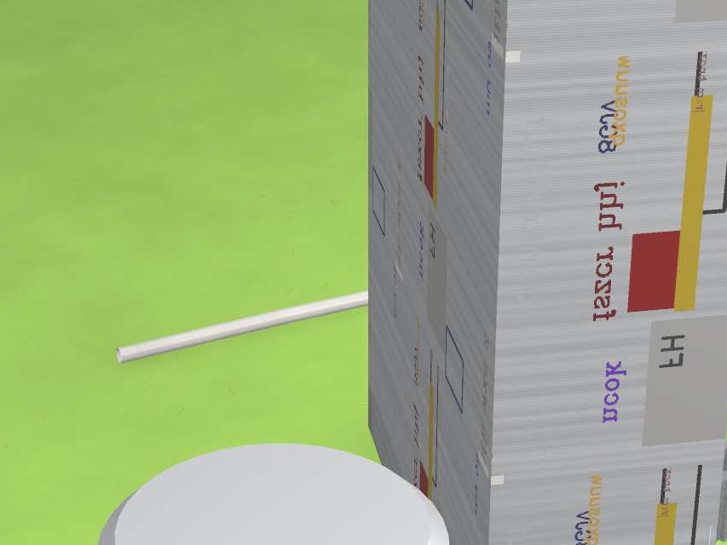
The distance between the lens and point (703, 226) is 421 mm.
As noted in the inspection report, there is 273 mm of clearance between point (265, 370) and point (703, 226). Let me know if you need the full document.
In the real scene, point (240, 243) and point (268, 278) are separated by 36 mm, point to point.
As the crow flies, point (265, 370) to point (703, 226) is 273 mm.
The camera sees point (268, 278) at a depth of 731 mm.
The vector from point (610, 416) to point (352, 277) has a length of 302 mm.
